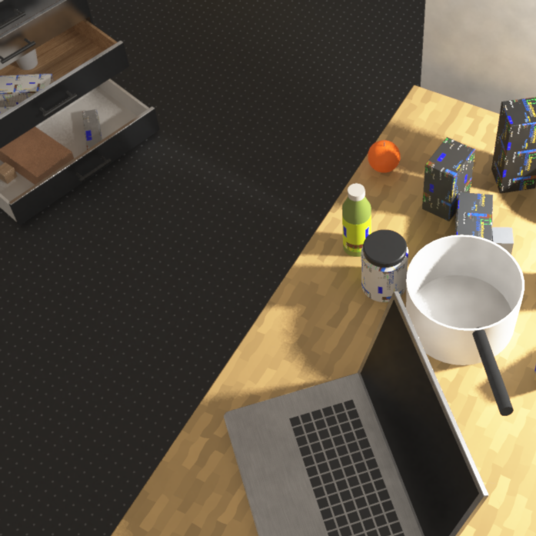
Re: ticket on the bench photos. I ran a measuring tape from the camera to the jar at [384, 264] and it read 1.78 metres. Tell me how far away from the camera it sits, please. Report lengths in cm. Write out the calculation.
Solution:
Depth = 178.0 cm, as given
Answer: 178.0 cm
